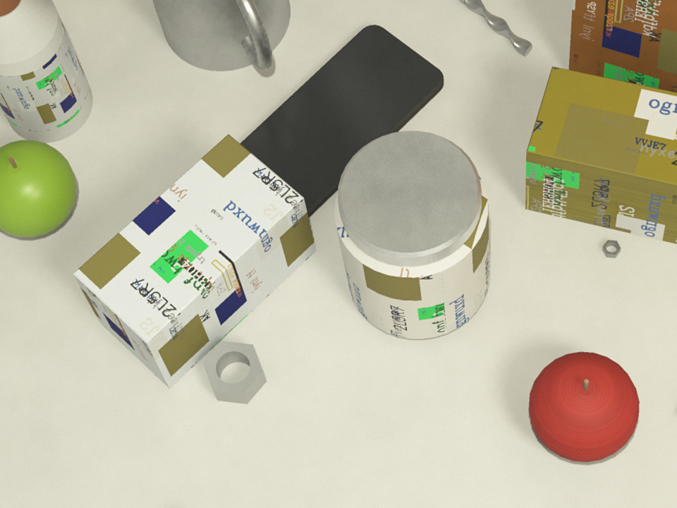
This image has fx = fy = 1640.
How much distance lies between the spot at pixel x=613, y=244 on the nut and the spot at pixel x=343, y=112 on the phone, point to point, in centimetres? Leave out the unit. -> 19.4
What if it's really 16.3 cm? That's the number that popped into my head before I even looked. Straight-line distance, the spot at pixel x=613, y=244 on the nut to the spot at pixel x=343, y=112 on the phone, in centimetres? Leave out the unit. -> 19.4
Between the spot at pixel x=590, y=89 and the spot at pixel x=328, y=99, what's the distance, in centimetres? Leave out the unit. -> 18.1
